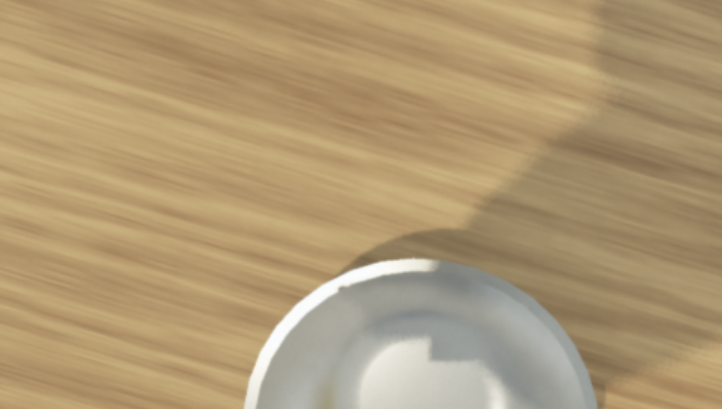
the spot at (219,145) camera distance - 0.187 m
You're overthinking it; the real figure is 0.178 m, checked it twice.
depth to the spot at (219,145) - 0.178 m
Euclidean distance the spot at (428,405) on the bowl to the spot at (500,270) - 0.045 m
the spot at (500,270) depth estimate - 0.168 m
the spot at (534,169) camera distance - 0.165 m
